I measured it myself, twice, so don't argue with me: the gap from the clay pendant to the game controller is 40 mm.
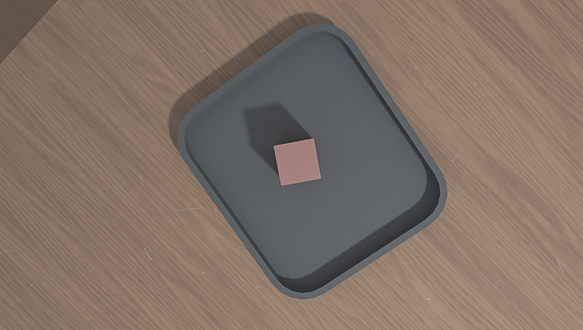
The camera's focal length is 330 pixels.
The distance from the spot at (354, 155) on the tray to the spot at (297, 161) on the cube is 65 mm.
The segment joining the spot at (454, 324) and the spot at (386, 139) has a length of 199 mm.
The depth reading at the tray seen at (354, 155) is 318 mm.
